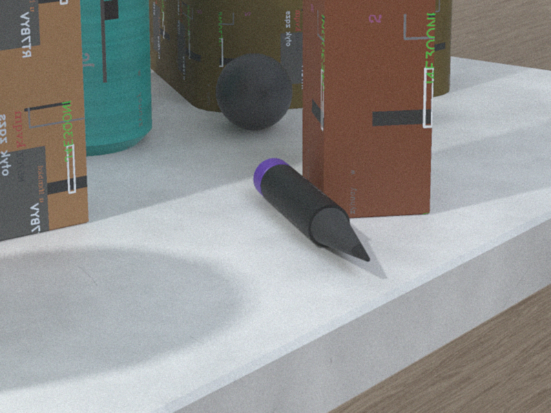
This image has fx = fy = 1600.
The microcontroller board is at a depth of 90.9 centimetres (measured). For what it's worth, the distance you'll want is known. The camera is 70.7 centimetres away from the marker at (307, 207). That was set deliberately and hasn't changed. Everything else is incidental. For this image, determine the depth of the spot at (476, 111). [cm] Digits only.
94.3
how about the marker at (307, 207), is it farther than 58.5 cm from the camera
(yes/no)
Yes
